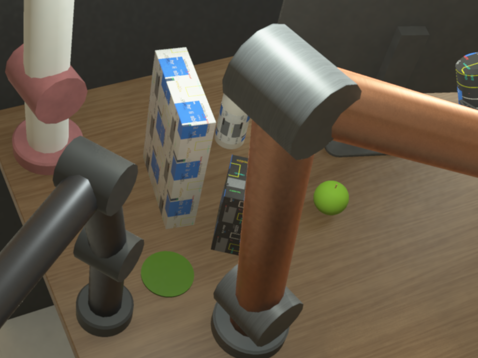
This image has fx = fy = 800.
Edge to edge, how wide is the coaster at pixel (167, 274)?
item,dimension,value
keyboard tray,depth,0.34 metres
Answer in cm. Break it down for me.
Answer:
Distance from the camera ≈ 141.9 cm
Opposite edges: (140, 274), (194, 274)
Size in the image = 194 − 140 = 54 px
Actual size = distance from the camera × size in the image / focal length = 141.9 × 54 / 800 = 9.6 cm
